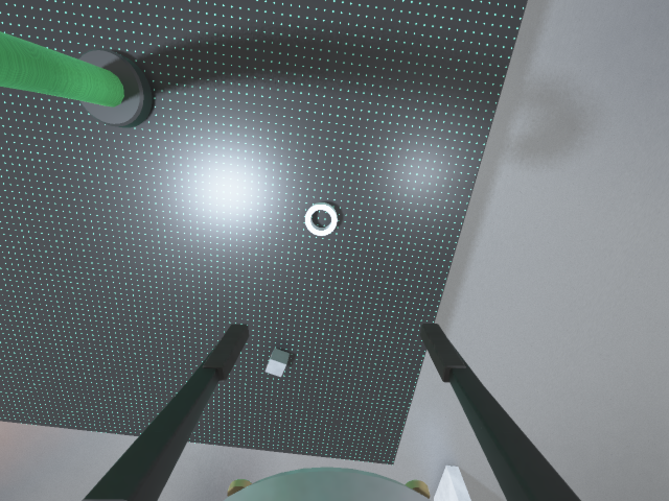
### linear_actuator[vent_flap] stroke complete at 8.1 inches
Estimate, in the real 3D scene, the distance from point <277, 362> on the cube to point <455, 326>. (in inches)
37.5 inches.

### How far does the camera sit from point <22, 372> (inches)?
20.9 inches.

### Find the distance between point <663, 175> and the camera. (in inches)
38.1 inches.

